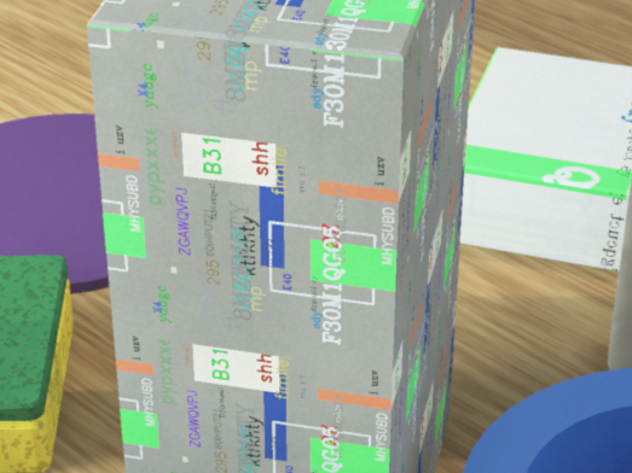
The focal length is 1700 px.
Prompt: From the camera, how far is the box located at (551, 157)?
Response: I'd say 52.7cm.

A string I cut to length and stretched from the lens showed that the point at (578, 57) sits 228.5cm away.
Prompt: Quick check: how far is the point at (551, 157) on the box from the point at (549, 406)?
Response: Straight line: 15.1cm.

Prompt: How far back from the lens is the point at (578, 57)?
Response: That's 228.5cm.

